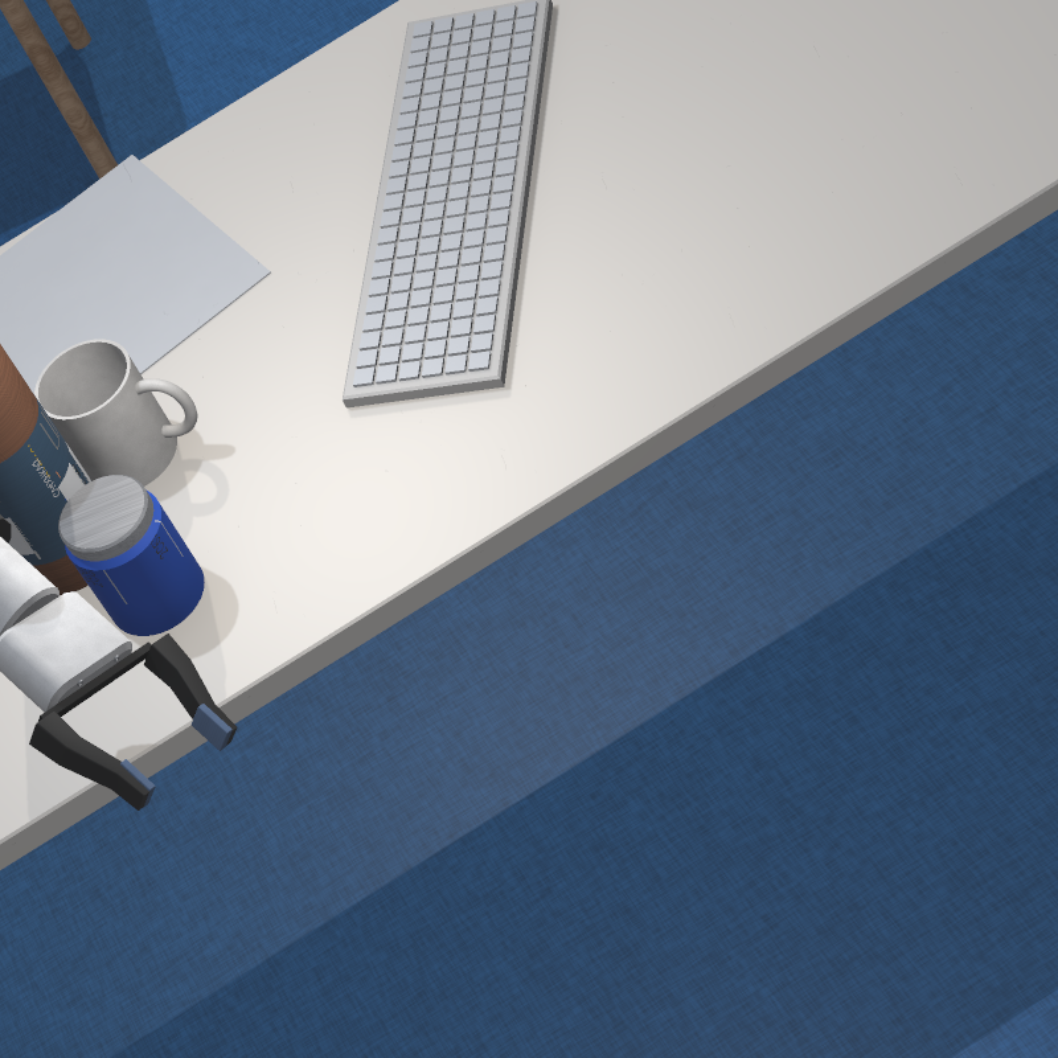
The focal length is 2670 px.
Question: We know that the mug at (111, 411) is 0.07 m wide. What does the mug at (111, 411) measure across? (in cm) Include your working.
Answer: Actual span ~ 7.0 cm (given)
No estimate is needed, so the answer is 7.0 cm.
